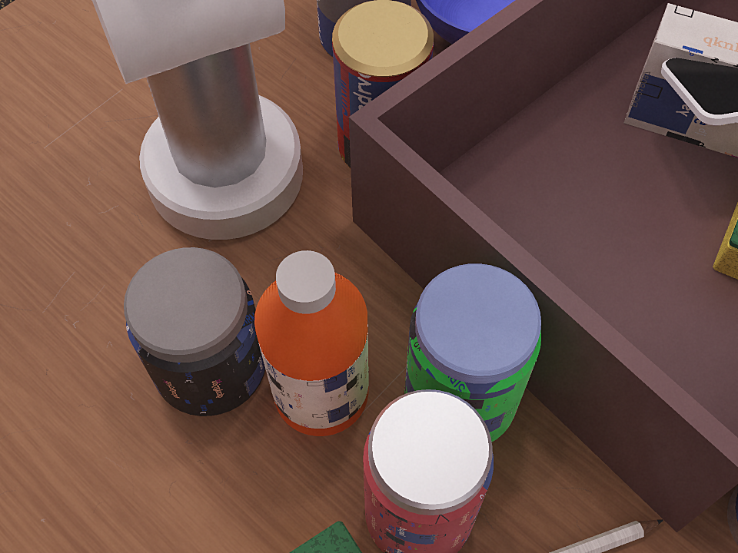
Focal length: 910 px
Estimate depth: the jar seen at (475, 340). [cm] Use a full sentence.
In camera coordinates, the jar seen at (475, 340) has a depth of 48.4 centimetres.
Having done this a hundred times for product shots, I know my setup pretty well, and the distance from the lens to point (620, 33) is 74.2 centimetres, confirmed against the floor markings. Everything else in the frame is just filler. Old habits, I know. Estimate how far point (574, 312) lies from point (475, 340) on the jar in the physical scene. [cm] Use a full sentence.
As the crow flies, point (475, 340) on the jar to point (574, 312) is 5.8 centimetres.
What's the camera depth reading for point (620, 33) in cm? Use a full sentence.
The distance between the lens and point (620, 33) is 74.2 centimetres.
